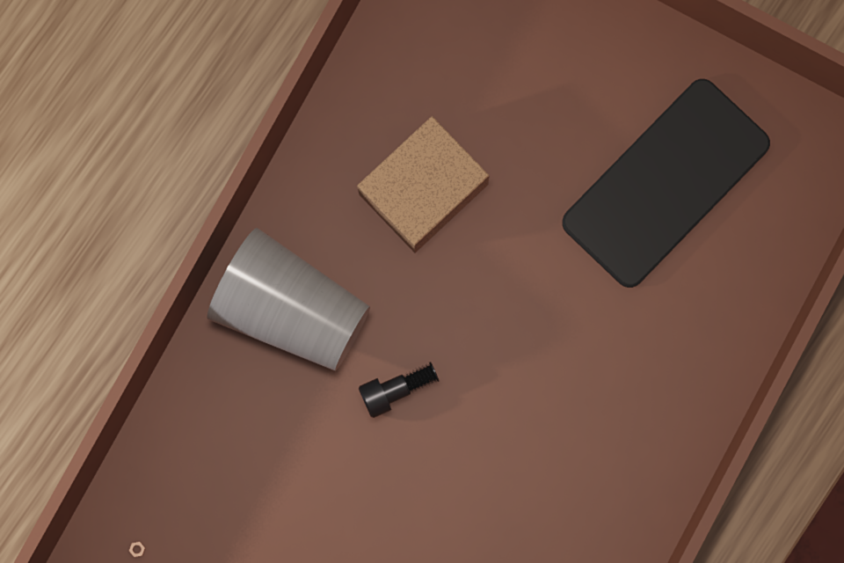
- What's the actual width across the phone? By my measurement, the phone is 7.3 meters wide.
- 7.3 meters can't be right. It looks like about 0.07 meters.
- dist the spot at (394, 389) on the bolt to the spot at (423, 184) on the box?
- 0.14 meters
